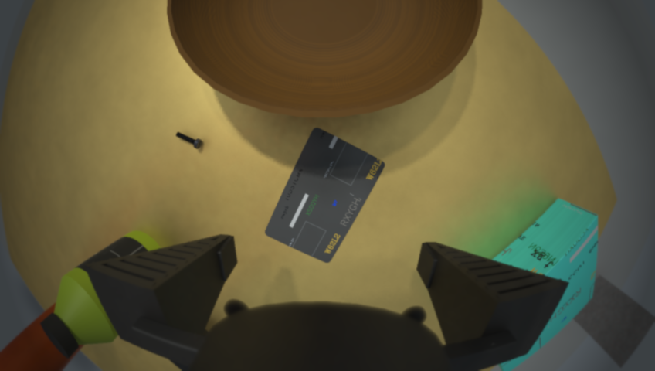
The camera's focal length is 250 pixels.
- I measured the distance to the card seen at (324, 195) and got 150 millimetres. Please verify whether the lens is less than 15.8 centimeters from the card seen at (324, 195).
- Yep
